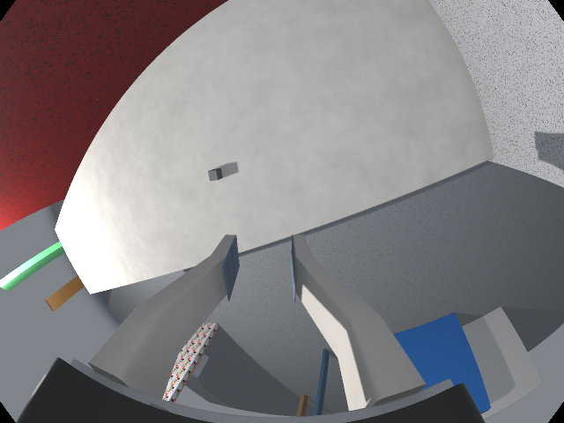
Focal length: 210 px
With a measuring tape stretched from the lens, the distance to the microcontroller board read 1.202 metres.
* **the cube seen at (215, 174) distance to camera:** 0.387 metres
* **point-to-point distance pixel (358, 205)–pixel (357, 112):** 0.165 metres
